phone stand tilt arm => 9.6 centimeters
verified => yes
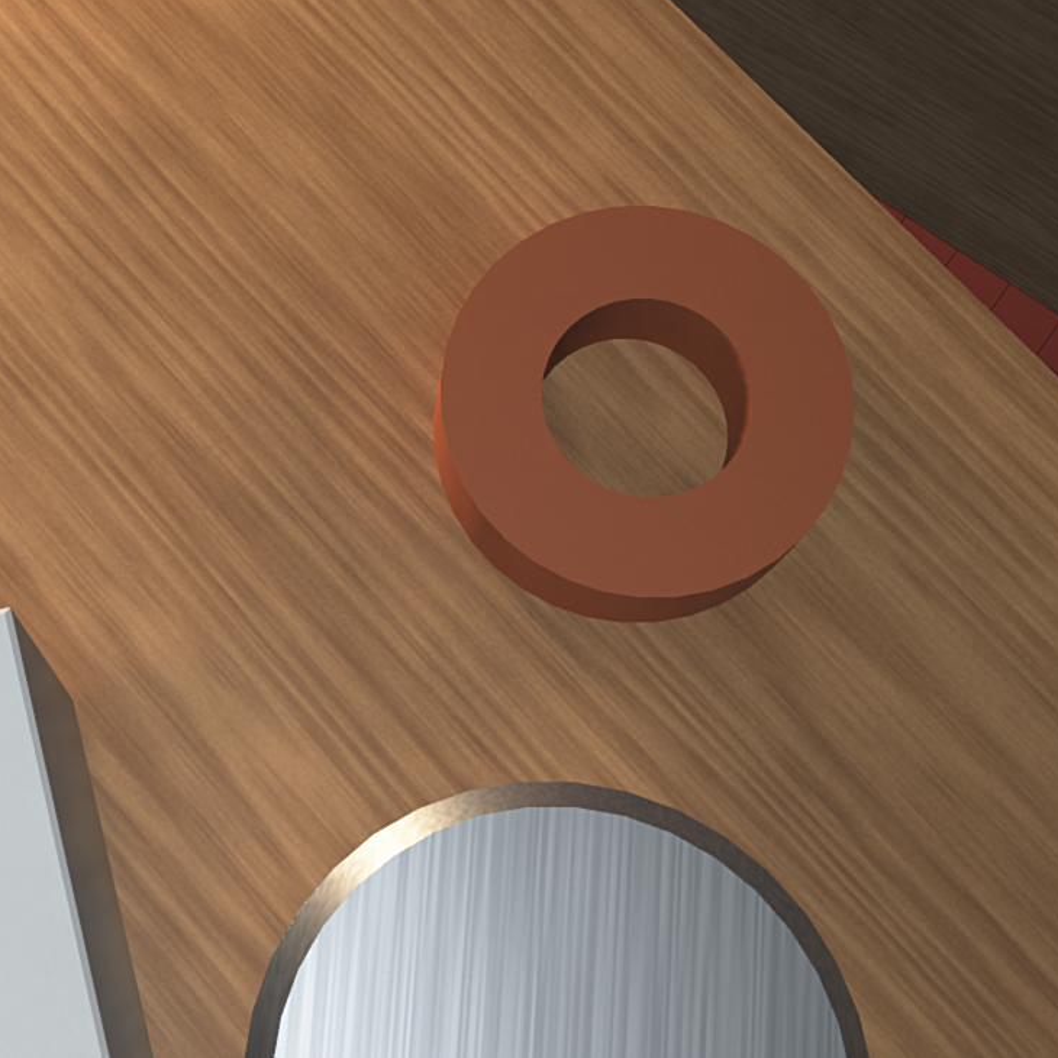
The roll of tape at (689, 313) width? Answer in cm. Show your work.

Depth ≈ 32.1 cm
Edge pixels: (488, 560), (786, 262)
Apparent span = √((786 − 488)² + (560 − 262)²) = 421 px
Focal length ≈ 2070 px
True span = depth × apparent span / focal length = 32.1 × 421 / 2070 = 6.5 cm
